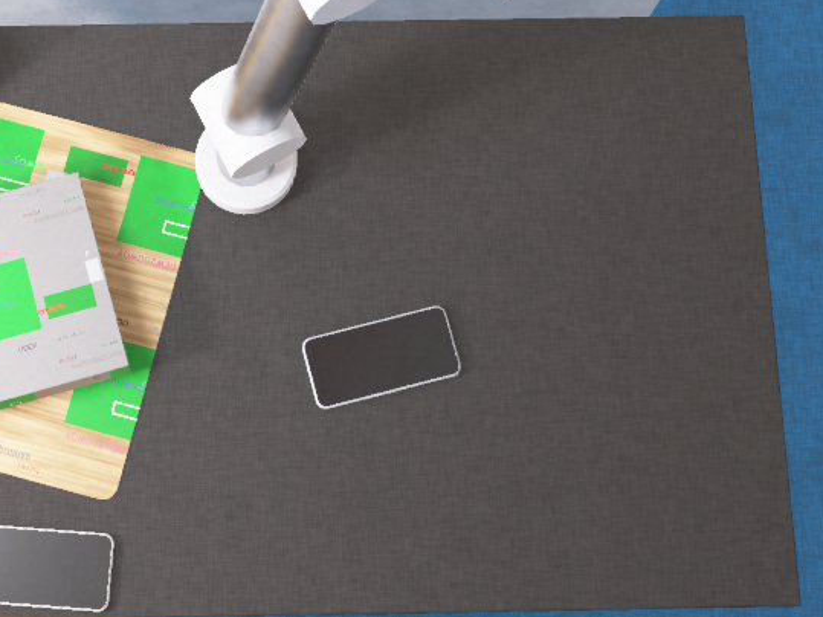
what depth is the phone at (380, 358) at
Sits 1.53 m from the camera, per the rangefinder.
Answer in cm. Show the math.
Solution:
Depth ≈ 153.0 cm (from the question)
So the depth is 153.0 cm.
